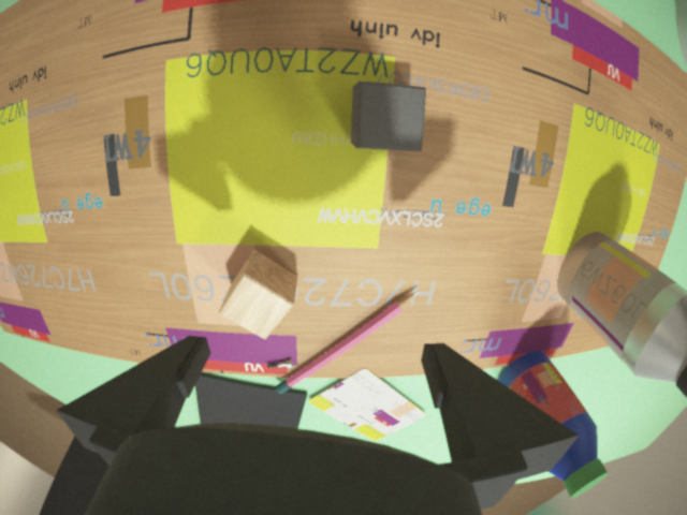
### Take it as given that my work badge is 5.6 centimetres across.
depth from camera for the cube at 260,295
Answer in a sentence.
The camera sees the cube at 260,295 at a depth of 14 centimetres.

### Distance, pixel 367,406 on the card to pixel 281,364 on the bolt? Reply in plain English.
Straight-line distance, pixel 367,406 on the card to pixel 281,364 on the bolt: 8 centimetres.

